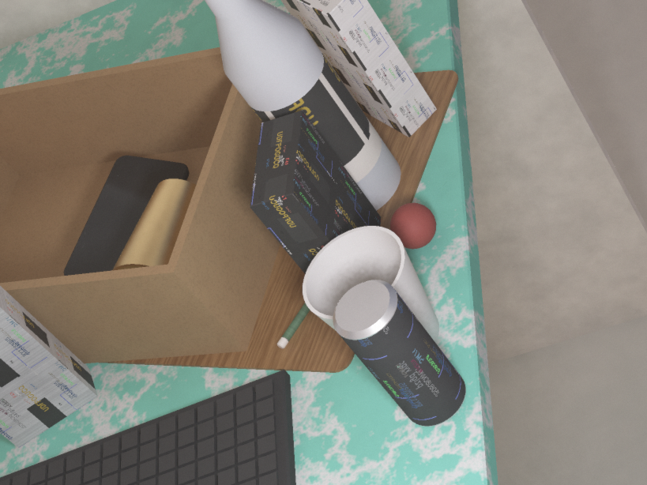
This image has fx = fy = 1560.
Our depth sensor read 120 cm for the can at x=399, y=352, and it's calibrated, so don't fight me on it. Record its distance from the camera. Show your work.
Distance ~ 120.0 cm (from the question)
So the depth is 120.0 cm.
